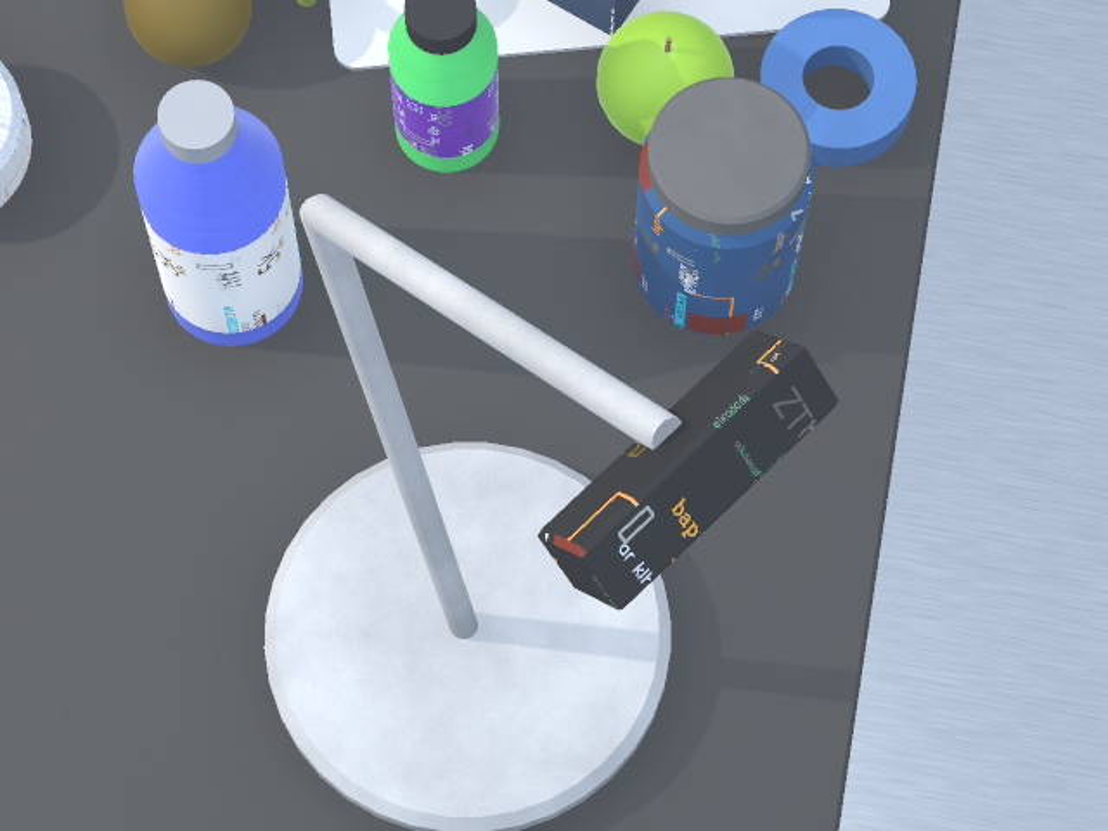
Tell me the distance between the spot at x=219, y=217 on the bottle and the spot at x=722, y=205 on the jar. Around 0.2 metres, point to point.
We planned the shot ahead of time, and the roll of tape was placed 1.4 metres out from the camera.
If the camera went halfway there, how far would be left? It works out to 0.7 metres.
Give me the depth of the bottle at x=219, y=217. 1.3 metres.
